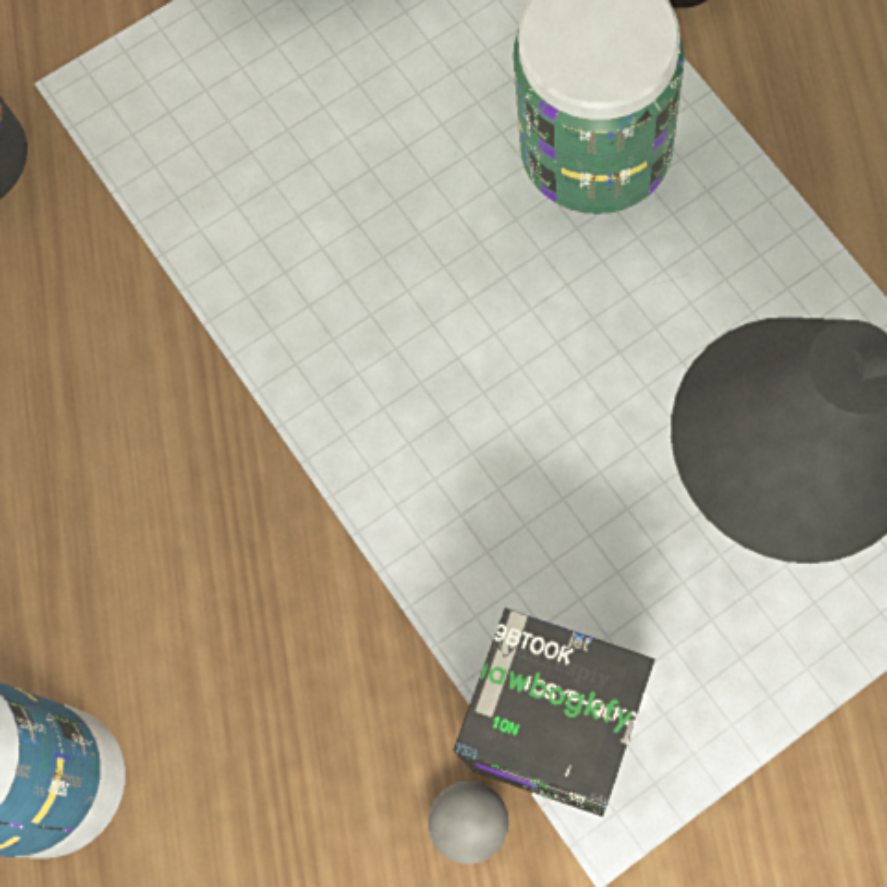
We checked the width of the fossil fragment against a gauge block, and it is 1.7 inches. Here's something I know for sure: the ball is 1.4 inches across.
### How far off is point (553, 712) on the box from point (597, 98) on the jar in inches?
11.2 inches.

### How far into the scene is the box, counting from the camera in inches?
23.9 inches.

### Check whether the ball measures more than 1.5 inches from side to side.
Nope.

